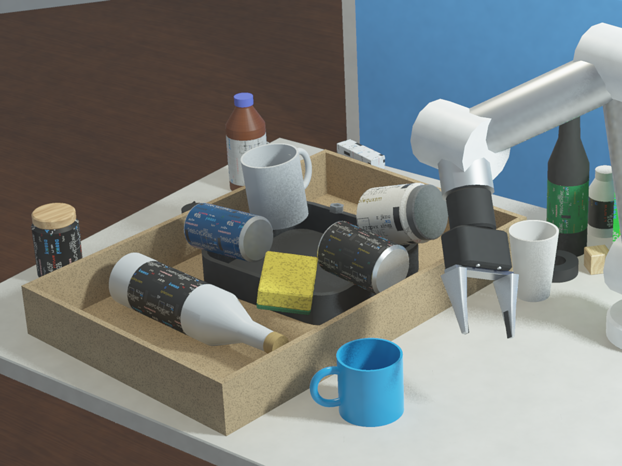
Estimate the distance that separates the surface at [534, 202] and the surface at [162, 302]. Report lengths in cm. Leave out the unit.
90
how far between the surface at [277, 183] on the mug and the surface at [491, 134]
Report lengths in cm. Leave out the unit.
47
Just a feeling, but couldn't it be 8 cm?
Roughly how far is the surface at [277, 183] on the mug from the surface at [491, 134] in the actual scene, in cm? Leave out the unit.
47
